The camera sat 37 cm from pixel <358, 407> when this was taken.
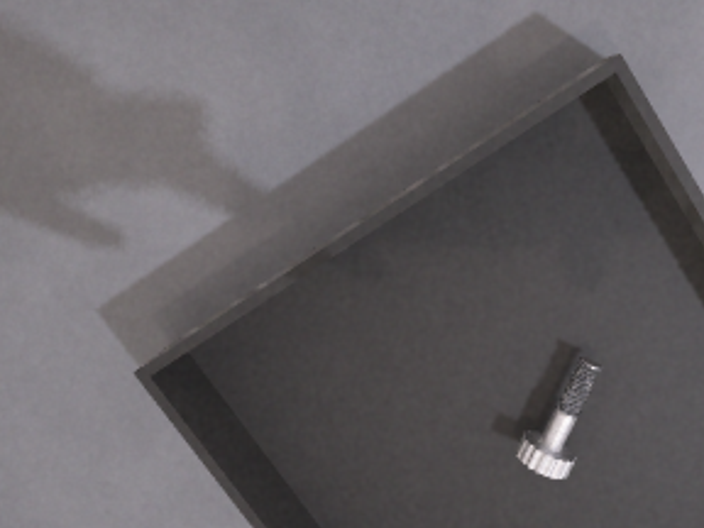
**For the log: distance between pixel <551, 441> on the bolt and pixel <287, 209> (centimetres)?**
14.8 cm

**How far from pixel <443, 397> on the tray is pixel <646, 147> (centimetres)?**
13.6 cm

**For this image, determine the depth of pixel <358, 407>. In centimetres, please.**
37 cm

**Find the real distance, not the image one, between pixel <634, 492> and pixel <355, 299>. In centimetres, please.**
15.1 cm

